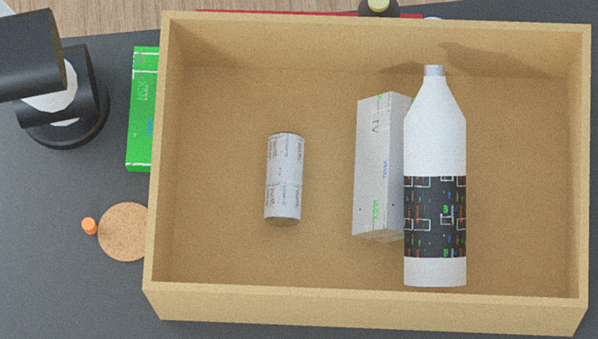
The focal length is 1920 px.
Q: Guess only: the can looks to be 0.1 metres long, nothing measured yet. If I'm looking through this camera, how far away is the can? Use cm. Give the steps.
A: True size: about 14.0 cm
Endpoints: (281, 227), (286, 131)
Size in the image = sqrt((286 - 281)^2 + (227 - 131)^2) = 96 px
Distance = focal length * true size / size in the image = 1920 * 14.0 / 96 = 280.0 cm
